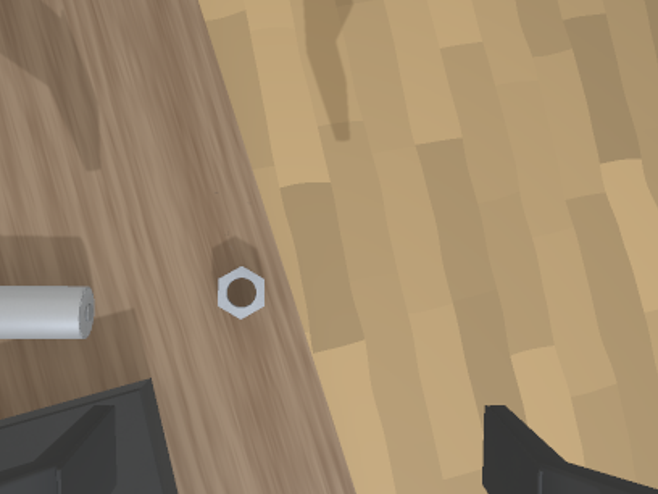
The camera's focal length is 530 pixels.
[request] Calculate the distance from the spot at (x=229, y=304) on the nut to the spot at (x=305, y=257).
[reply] Somewhere around 4 cm.
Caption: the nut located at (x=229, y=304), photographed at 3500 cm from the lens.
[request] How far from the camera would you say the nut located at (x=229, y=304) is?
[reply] Roughly 21.7 cm. The 3500 cm figure must have the wrong number or unit.
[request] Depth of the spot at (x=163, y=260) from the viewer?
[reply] Looks like 22.4 cm.
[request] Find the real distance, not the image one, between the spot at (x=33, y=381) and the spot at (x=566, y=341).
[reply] 23.5 cm
